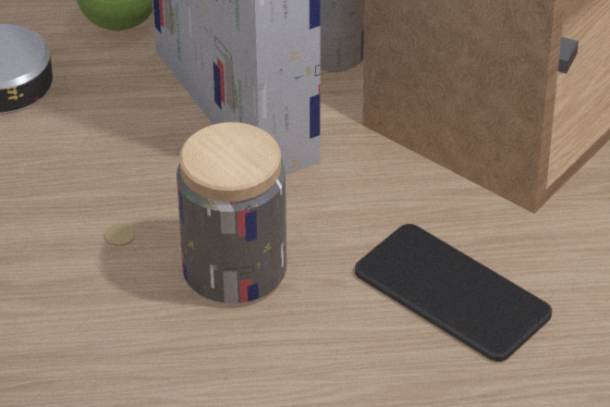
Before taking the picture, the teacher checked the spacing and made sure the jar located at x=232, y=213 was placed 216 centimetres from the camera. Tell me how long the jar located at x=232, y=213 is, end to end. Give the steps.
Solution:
Distance from the camera ≈ 216.0 cm (given)
Edges: (229, 122), (234, 302)
Apparent size = √((234 - 229)² + (302 - 122)²) = 180 px
Focal length ≈ 2100 px
True size = distance from the camera · apparent size / focal length = 216.0 · 180 / 2100 = 18.5 cm
